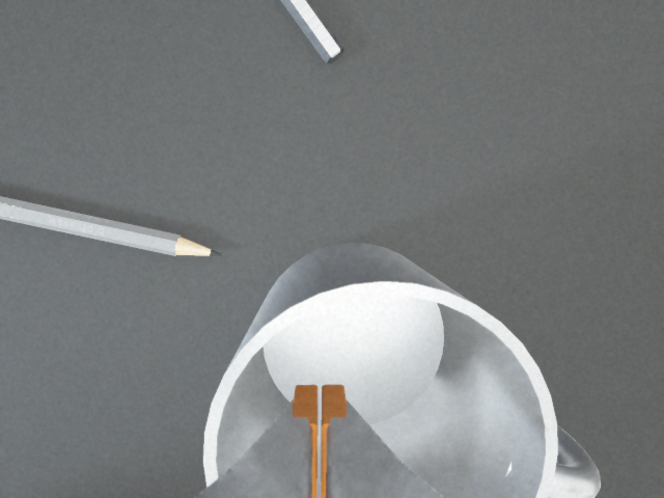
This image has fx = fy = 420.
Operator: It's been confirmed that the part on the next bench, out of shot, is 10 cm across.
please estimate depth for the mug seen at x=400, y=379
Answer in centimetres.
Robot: 18.9 cm
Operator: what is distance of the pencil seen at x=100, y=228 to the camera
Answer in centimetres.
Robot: 17.3 cm
